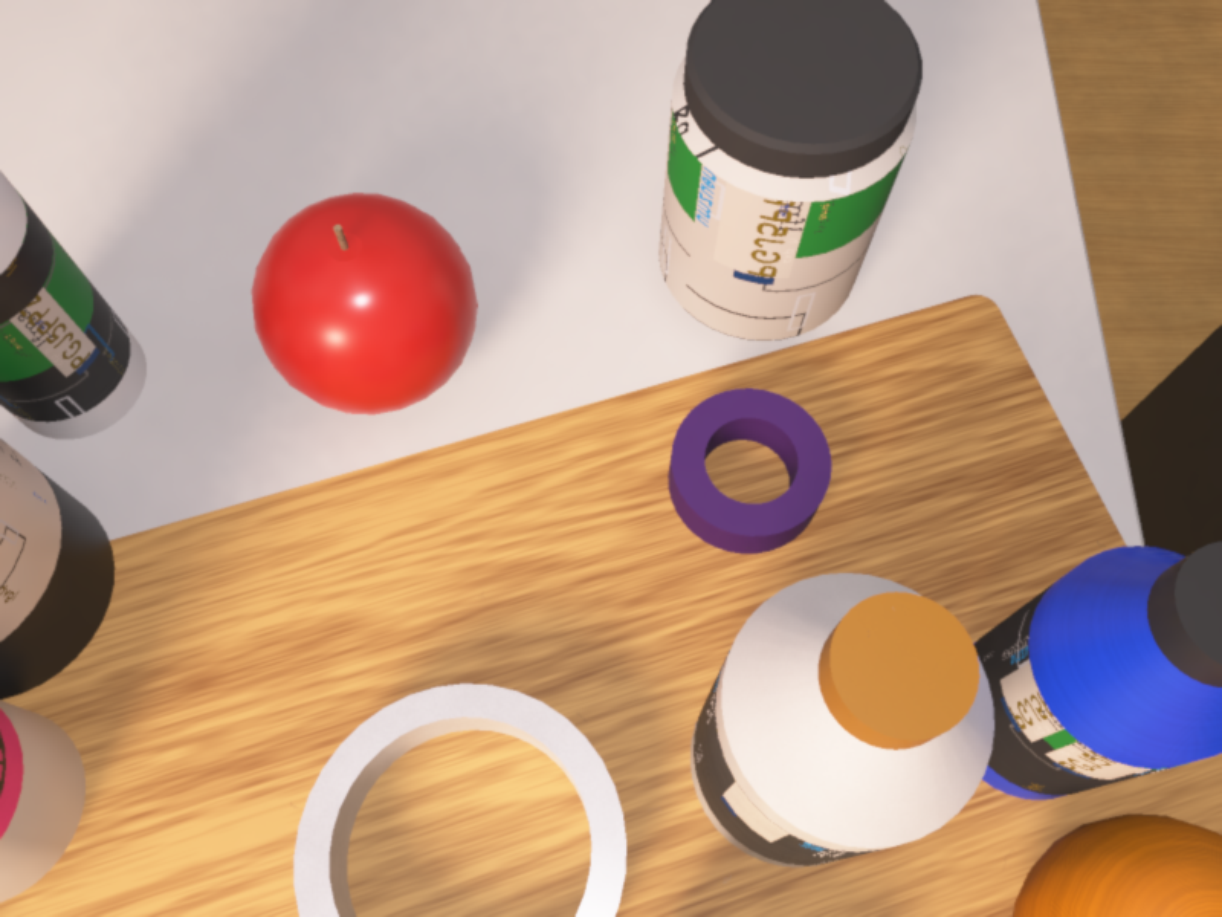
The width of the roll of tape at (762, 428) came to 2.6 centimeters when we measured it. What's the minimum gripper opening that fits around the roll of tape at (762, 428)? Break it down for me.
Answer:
Actual size = 2.6 cm (from the question)
Answer: 2.6 cm
